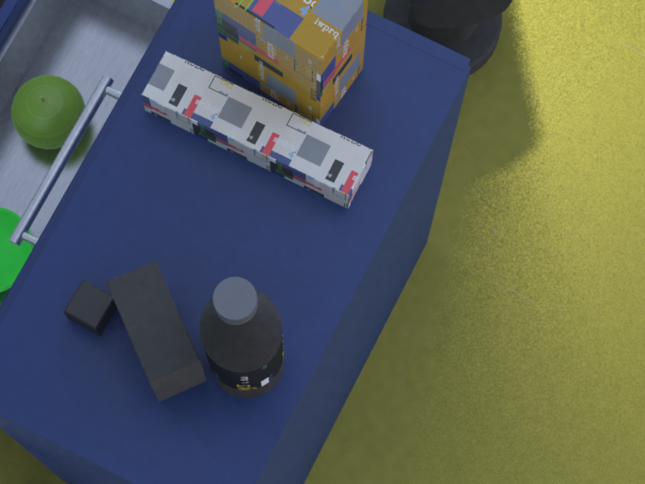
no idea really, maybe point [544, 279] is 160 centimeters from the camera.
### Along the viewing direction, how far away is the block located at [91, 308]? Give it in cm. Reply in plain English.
Approximately 137 centimeters.

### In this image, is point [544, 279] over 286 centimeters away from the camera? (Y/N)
N

